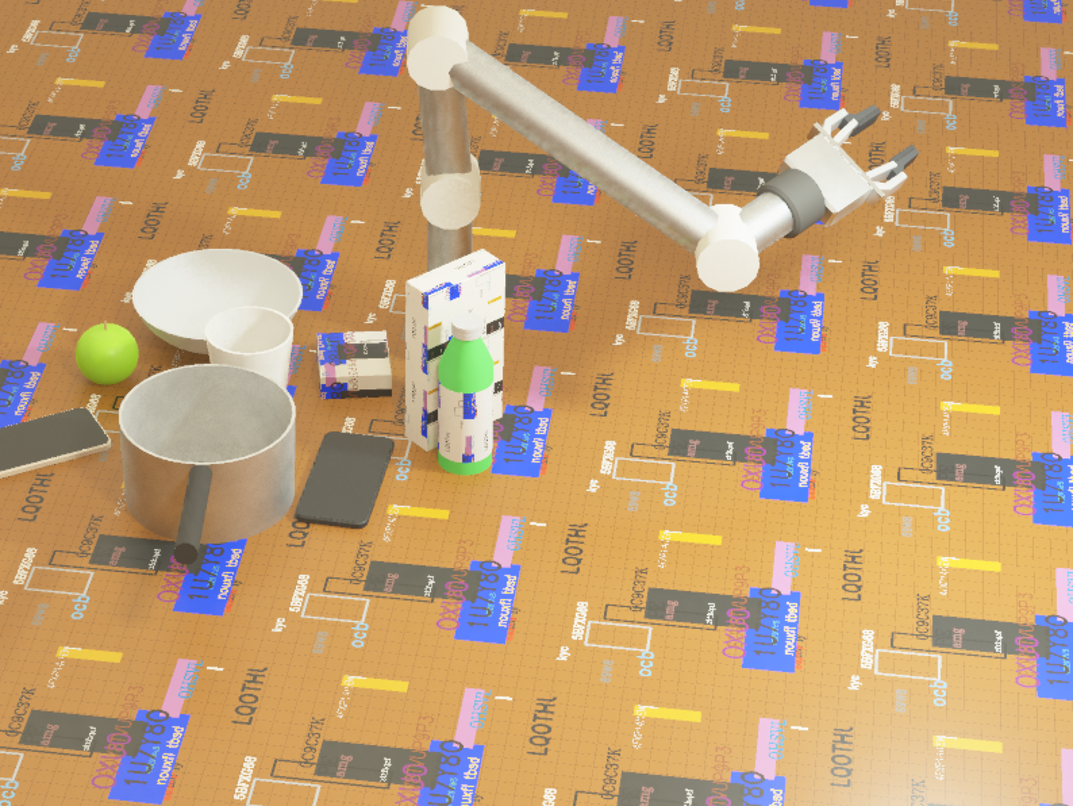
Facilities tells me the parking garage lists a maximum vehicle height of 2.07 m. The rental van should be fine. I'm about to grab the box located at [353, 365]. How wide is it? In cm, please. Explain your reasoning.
Distance from the camera ≈ 323.1 cm
Edge pixels: (318, 366), (390, 363)
Size in the image = √((390 - 318)² + (366 - 363)²) = 72 px
Focal length ≈ 3170 px
Physical size = distance from the camera · size in the image / focal length = 323.1 · 72 / 3170 = 7.3 cm
